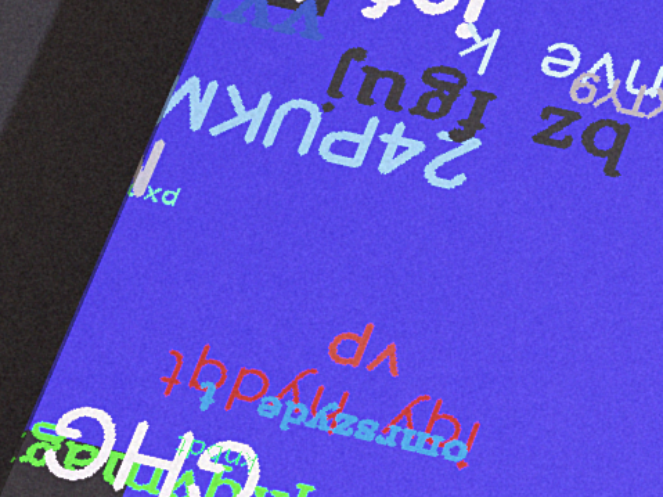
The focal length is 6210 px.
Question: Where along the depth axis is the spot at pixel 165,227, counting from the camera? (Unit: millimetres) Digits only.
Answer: 804

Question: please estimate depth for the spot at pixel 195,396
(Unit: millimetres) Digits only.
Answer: 789

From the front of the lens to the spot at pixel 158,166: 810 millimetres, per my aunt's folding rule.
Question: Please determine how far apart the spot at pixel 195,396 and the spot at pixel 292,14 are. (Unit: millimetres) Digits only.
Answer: 61

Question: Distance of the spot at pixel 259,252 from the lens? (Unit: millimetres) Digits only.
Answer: 801

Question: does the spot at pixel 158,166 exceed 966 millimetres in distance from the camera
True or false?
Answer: False

